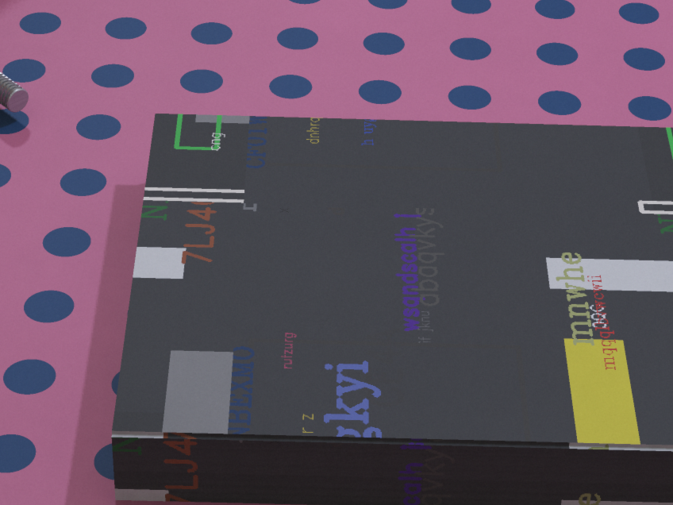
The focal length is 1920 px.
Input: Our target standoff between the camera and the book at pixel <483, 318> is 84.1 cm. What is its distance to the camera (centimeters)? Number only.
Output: 47.9
